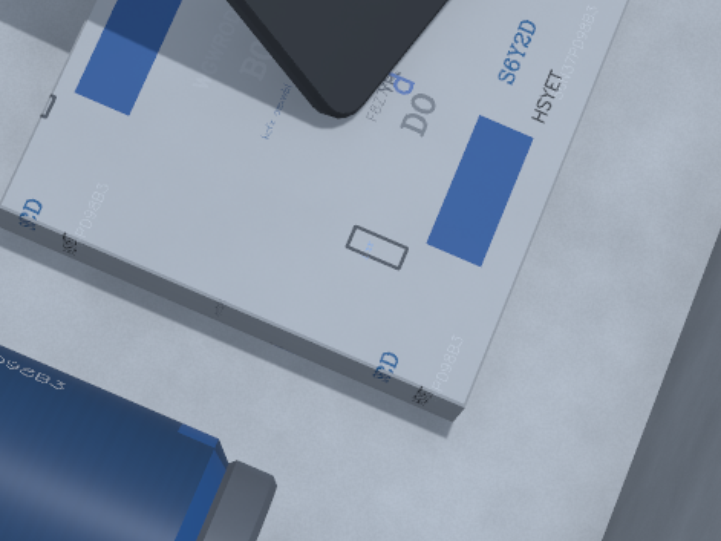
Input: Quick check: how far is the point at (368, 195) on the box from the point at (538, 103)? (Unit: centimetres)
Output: 6.1
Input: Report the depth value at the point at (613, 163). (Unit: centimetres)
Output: 76.6
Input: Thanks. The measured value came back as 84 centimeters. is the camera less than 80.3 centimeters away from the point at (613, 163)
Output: no
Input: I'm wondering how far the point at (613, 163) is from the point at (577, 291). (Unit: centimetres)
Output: 4.8
